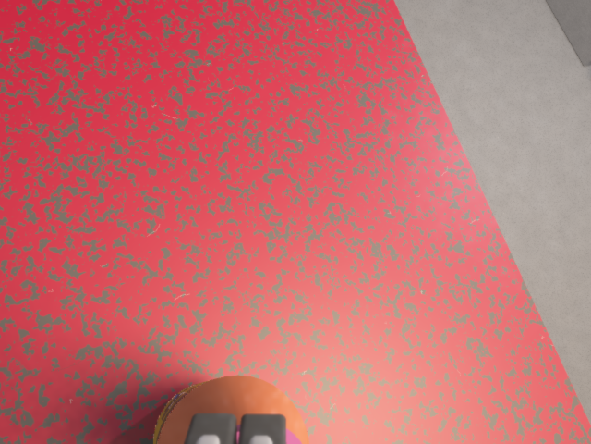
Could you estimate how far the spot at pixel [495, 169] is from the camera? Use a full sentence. The depth at the spot at pixel [495, 169] is 1381mm.
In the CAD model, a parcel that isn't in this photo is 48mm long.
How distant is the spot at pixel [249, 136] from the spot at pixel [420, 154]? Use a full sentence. The direct distance between the spot at pixel [420, 154] and the spot at pixel [249, 136] works out to 153mm.
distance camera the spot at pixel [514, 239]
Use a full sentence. Along the camera's viewing axis, the spot at pixel [514, 239] is 1310mm out.
